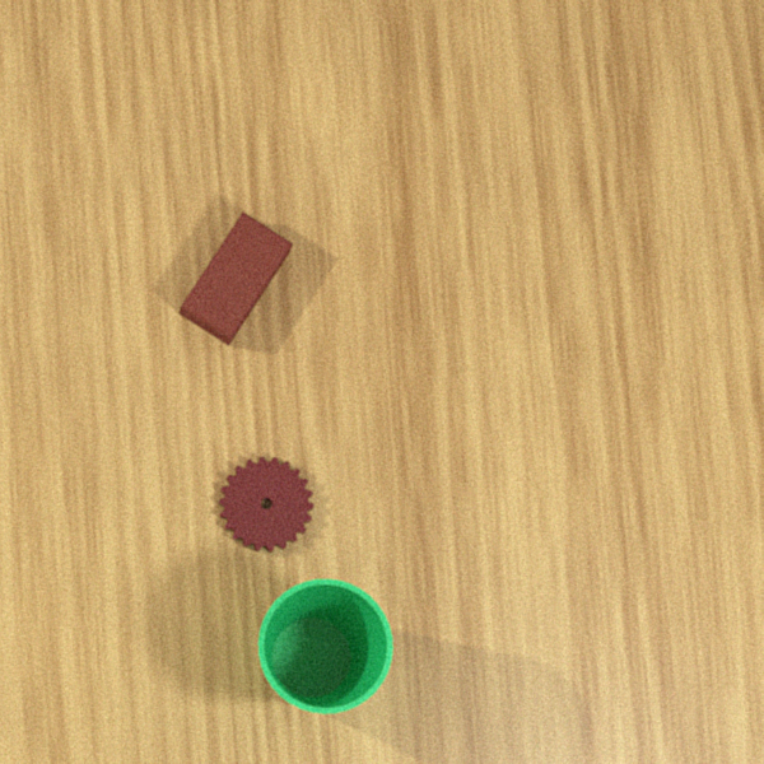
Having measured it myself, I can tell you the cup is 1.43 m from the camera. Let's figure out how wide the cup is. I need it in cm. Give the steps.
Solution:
Depth = 143.0 cm, as given
Opposite edges: (259, 646), (392, 646)
Apparent span = 392 − 259 = 133 px
Focal length ≈ 3190 px
True span = depth × apparent span / focal length = 143.0 × 133 / 3190 = 6.0 cm
